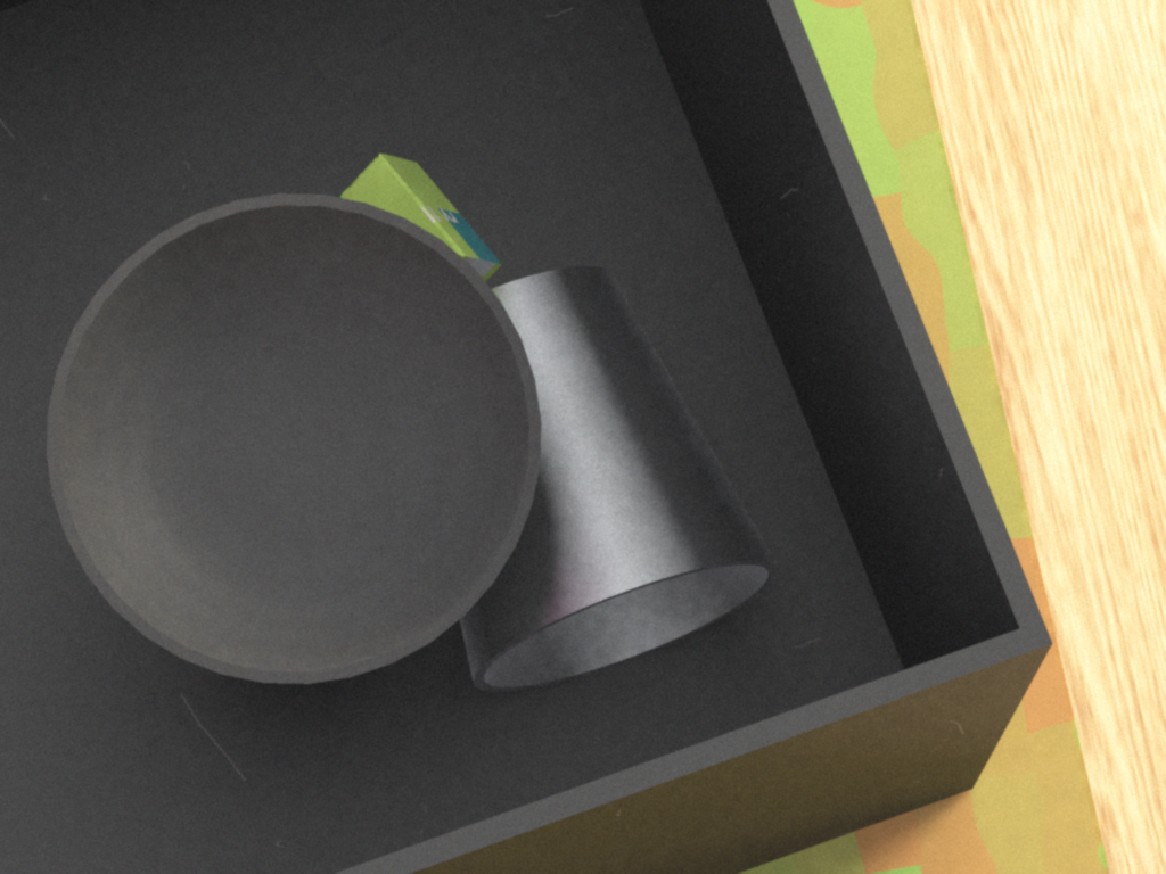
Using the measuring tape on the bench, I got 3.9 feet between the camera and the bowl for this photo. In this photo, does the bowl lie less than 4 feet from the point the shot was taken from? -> Yes.
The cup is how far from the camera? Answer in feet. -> Roughly 3.9 feet.
